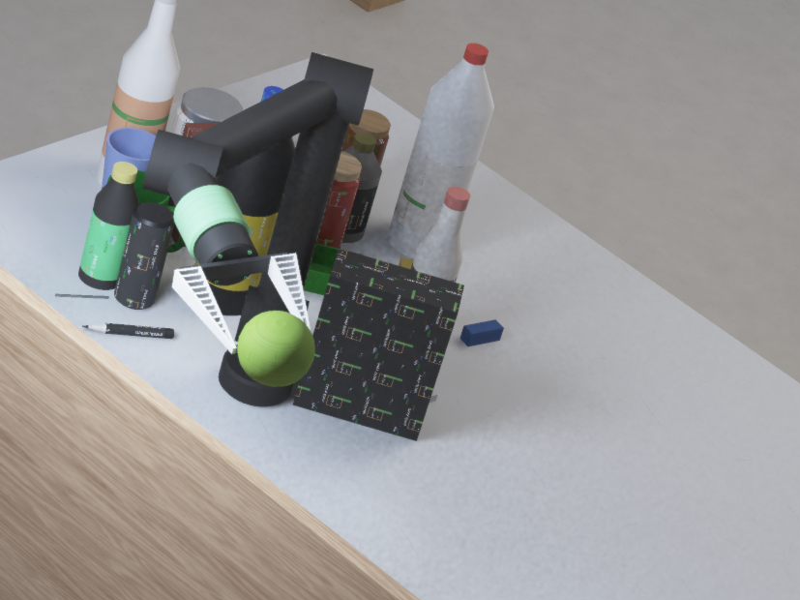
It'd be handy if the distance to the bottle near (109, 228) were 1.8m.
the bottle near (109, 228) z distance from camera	3.5m
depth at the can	3.5m
